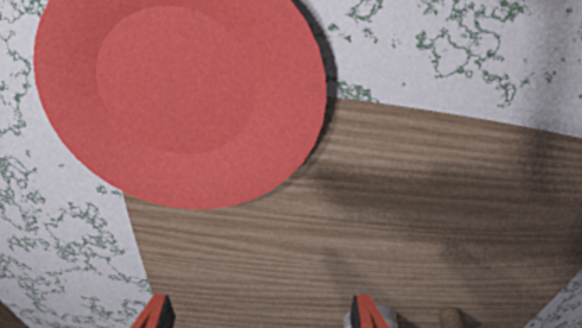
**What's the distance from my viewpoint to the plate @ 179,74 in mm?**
I'd estimate 218 mm.

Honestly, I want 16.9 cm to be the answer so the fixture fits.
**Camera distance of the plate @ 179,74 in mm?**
Depth: 218 mm.

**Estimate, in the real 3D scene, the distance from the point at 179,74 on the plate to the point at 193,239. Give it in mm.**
About 155 mm, straight-line.

